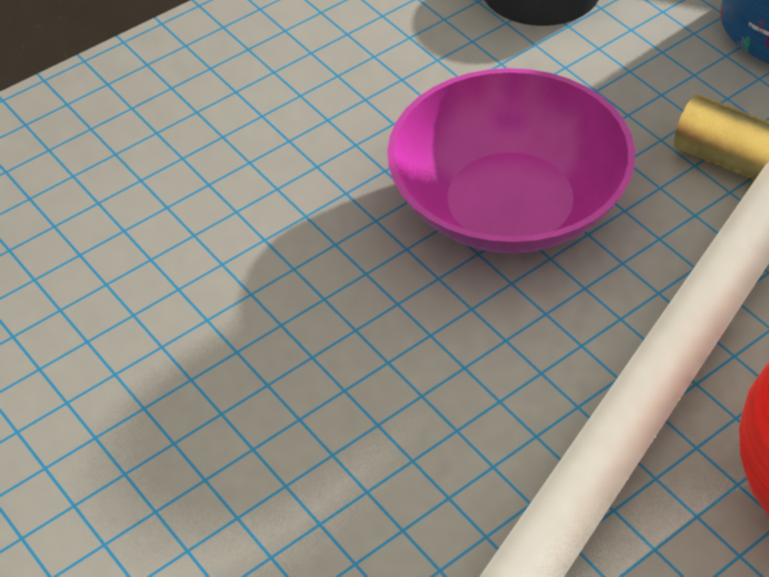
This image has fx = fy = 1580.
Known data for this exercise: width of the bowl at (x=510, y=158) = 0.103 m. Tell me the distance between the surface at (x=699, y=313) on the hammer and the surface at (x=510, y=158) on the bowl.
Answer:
0.131 m
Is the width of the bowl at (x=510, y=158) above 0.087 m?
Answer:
yes
